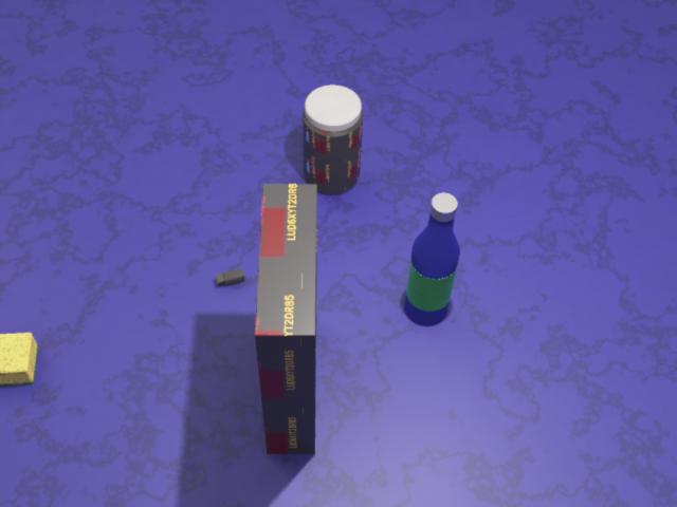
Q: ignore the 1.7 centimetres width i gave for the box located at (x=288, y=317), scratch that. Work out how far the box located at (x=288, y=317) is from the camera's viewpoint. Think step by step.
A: Actual span ≈ 5.9 cm
Edges: (256, 318), (315, 319)
Span in the image = sqrt((315 - 256)^2 + (319 - 318)^2) = 59 px
Focal length ≈ 940 px
Depth = focal length * actual span / span in the image = 940 * 5.9 / 59 = 94.0 cm
